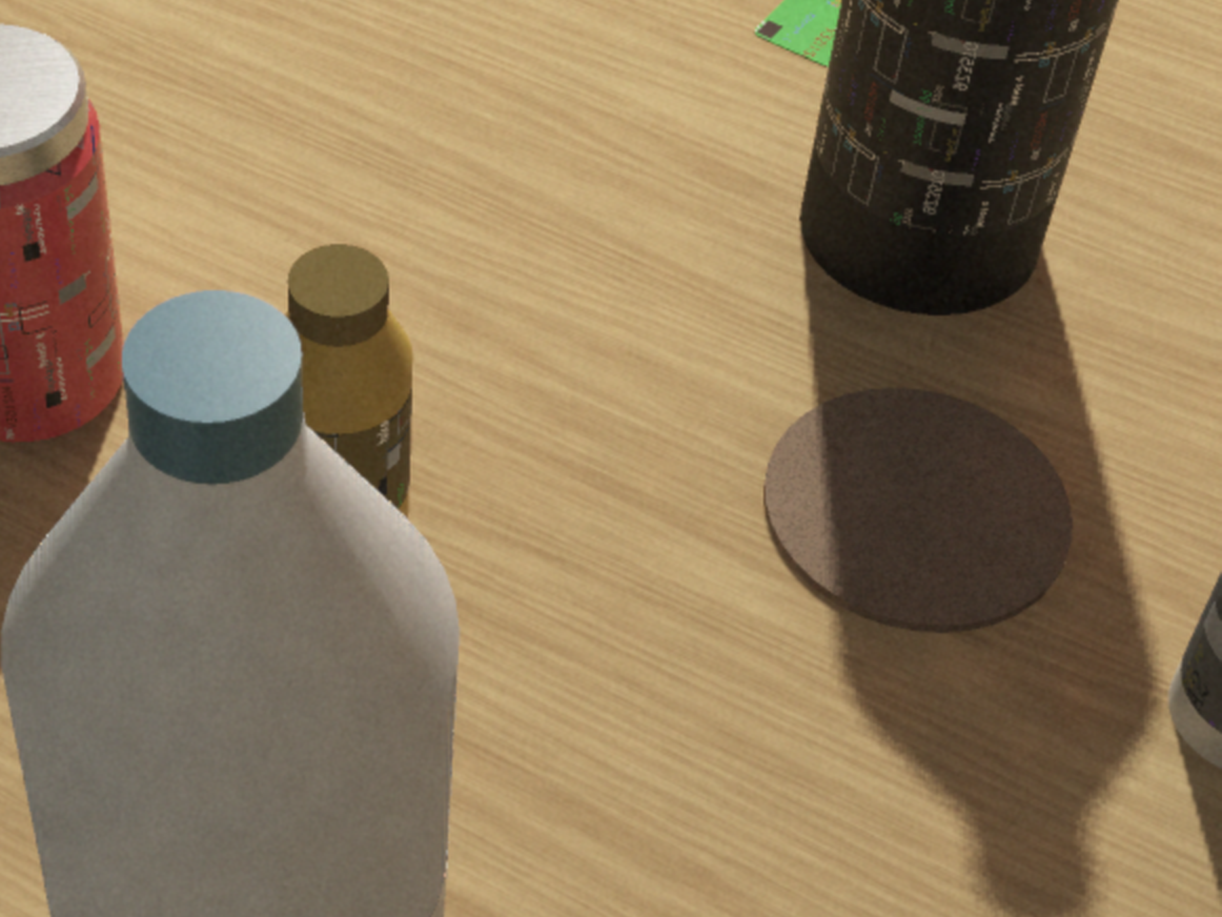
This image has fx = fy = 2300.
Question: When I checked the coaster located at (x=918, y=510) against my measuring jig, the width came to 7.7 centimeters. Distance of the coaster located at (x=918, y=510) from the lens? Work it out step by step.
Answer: Actual size = 7.7 cm (as stated)
Edges: (767, 480), (1070, 540)
Apparent size = sqrt((1070 - 767)^2 + (540 - 480)^2) = 309 px
Depth = focal length * actual size / apparent size = 2300 * 7.7 / 309 = 57.3 cm
